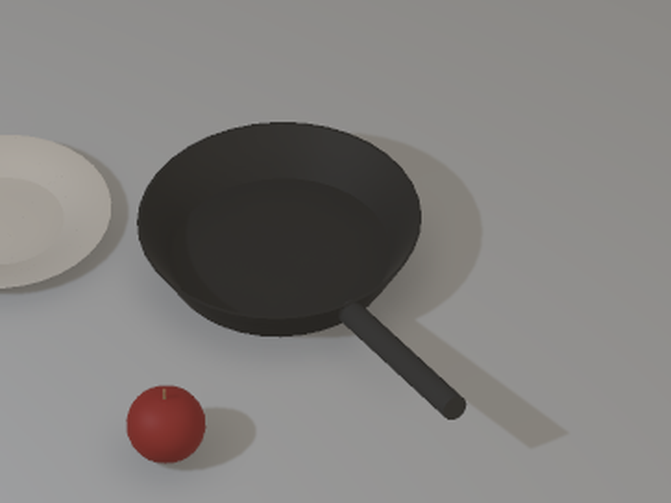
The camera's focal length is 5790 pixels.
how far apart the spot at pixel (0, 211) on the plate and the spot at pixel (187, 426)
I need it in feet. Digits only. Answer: 1.1
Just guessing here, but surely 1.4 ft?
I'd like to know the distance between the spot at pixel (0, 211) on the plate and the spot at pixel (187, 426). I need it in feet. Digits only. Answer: 1.1
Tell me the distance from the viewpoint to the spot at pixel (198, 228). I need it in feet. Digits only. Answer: 16.2
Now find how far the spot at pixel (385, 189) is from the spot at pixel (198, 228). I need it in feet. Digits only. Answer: 0.5
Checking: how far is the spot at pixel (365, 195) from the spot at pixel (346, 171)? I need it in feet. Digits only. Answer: 0.1
